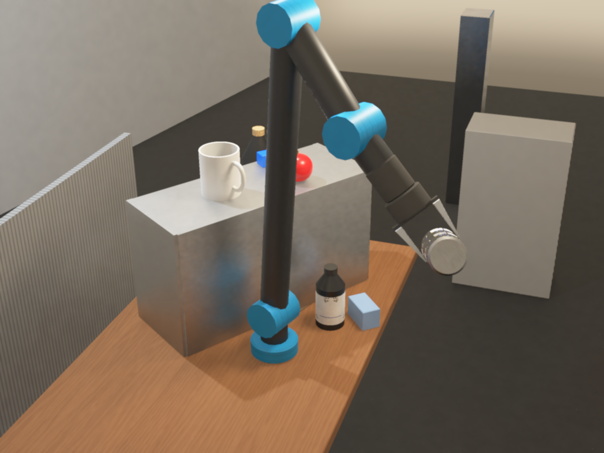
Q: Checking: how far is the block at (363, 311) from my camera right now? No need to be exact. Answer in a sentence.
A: It's about 186 cm away.
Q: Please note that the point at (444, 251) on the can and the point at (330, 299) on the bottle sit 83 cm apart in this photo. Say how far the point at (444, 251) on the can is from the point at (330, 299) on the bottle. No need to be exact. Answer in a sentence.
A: It comes to 83 cm.
